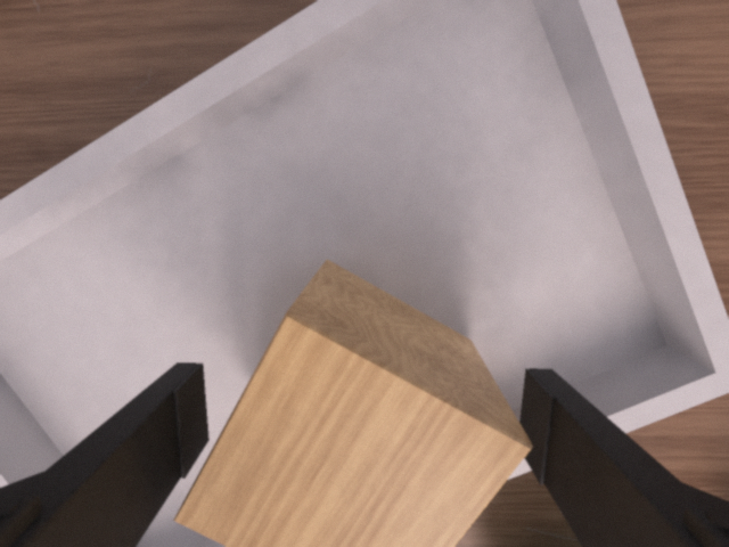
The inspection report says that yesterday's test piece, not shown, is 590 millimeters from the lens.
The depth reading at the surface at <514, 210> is 120 millimeters.
